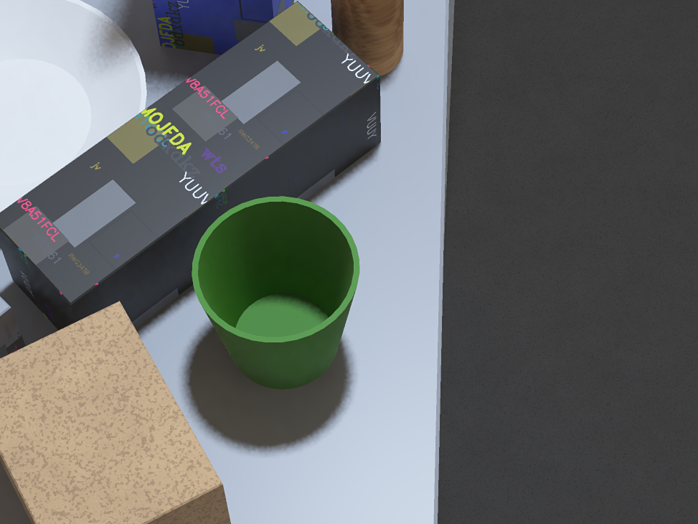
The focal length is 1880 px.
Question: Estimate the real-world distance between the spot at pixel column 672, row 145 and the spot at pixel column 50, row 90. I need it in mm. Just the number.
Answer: 1189

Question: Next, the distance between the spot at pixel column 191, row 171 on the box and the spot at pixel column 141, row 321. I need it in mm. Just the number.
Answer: 88

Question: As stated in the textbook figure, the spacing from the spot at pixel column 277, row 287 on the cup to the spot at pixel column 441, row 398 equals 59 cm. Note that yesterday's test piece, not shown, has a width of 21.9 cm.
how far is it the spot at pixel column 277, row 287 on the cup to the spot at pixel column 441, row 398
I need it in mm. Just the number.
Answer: 590

